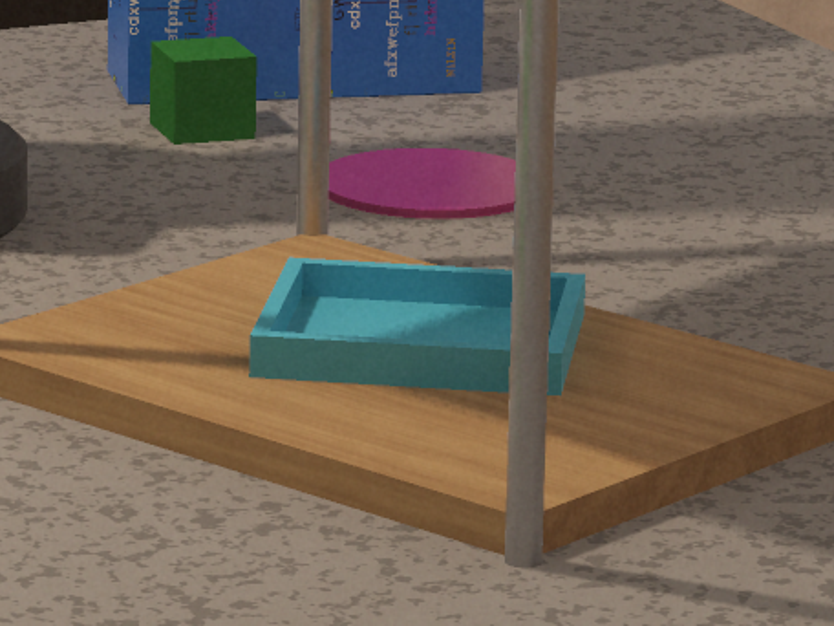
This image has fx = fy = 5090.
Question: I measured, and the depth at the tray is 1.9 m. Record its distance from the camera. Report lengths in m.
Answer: 1.9 m

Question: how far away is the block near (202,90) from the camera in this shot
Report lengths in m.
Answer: Roughly 2.2 m

